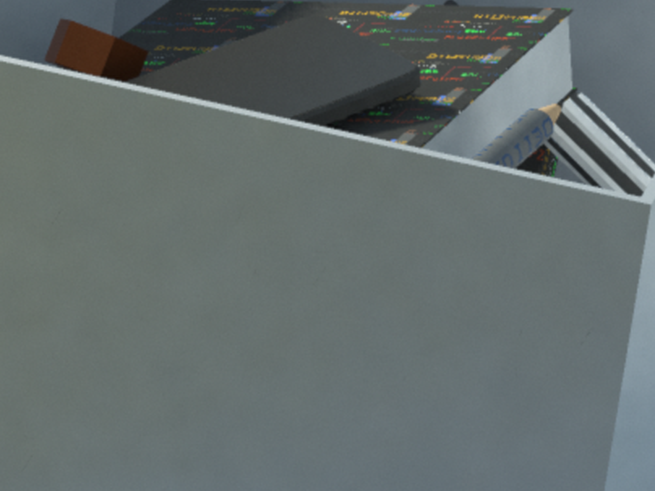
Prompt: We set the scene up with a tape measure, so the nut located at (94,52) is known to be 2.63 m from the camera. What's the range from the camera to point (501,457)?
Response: 2.42 m

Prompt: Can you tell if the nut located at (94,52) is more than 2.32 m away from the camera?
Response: yes

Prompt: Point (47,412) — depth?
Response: 2.47 m

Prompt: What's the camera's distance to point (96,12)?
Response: 2.93 m

